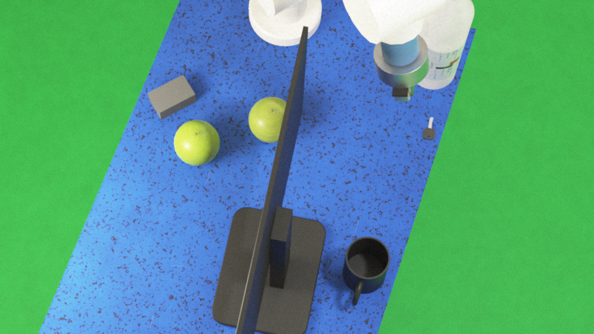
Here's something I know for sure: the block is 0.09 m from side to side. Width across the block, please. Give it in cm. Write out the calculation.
True size ≈ 9.0 cm (given)
No estimate is needed, so the answer is 9.0 cm.
